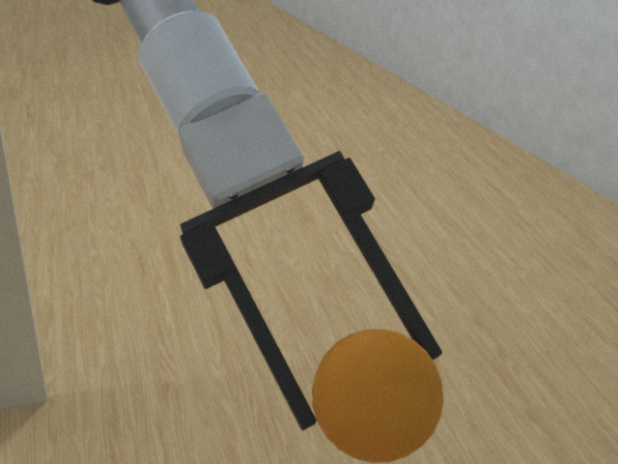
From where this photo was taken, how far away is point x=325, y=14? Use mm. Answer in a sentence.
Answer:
Relative to the camera, point x=325, y=14 sits at a depth of 4505 millimetres.
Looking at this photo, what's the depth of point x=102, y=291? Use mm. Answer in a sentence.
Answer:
The range from the camera to point x=102, y=291 is 2243 millimetres.
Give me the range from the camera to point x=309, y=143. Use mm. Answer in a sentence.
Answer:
The depth of point x=309, y=143 is 3203 millimetres.
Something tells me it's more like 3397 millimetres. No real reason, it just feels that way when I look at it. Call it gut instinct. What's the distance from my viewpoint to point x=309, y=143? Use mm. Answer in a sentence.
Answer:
Seen from the camera, point x=309, y=143 lies at a depth of 3203 millimetres.
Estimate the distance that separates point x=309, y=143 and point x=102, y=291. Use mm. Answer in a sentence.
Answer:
The straight-line distance between point x=309, y=143 and point x=102, y=291 is 1254 millimetres.
